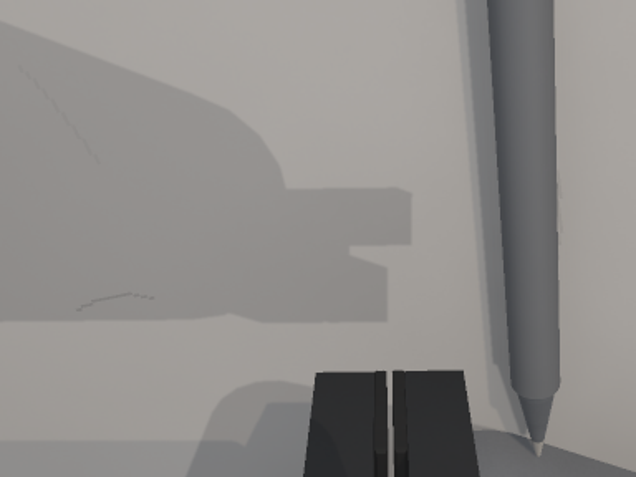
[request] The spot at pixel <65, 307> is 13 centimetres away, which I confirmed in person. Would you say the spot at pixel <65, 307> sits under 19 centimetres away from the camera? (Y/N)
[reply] Y
